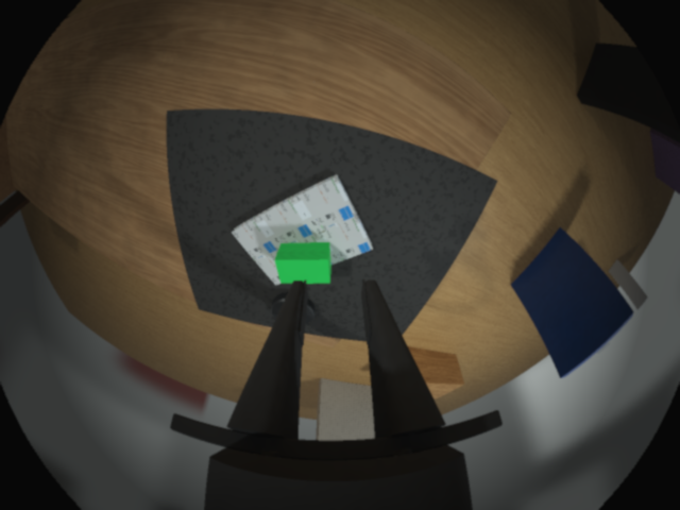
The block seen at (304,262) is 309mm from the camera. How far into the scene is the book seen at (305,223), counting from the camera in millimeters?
320mm

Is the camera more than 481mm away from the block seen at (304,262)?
no

